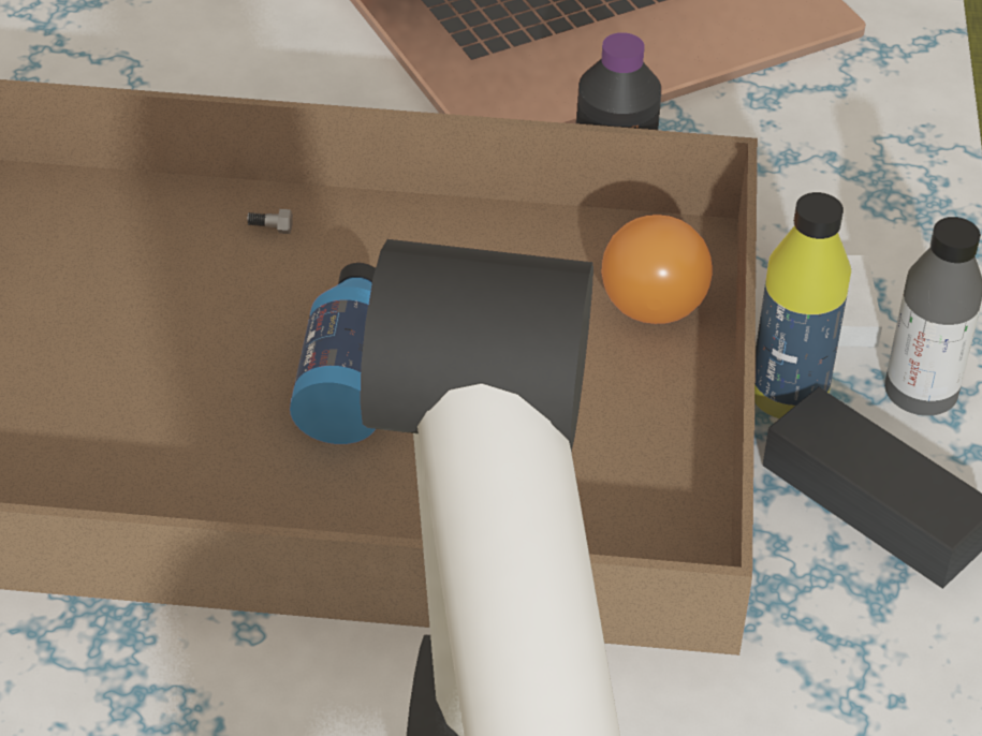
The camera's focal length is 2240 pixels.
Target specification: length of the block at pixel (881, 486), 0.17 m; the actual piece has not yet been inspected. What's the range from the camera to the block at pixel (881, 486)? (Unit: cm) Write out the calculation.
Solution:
True size ≈ 15.1 cm
Edges: (781, 417), (980, 553)
Size in pixels = √((980 - 781)² + (553 - 417)²) = 241 px
Distance from the camera = focal length · true size / size in pixels = 2240 · 15.1 / 241 = 140.3 cm
